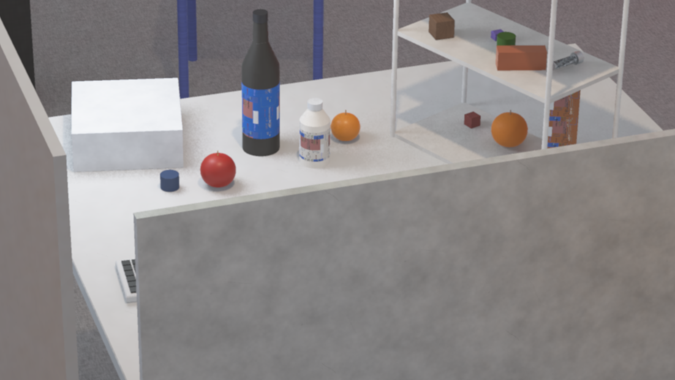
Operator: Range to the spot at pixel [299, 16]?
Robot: 6.76 metres.
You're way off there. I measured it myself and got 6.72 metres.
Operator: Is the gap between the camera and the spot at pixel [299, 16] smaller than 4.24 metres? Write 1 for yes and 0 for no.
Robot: 0
